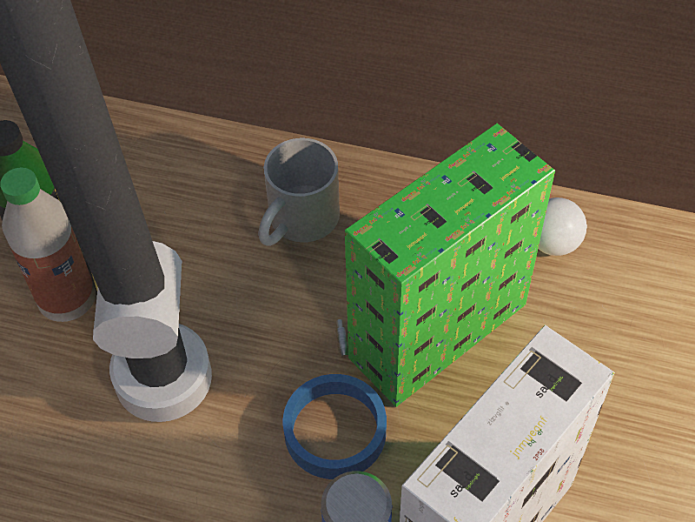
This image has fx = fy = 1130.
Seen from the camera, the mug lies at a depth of 115.4 cm.
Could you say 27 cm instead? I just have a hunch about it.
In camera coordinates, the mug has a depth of 115.4 cm.
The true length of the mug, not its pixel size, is 10.2 cm.
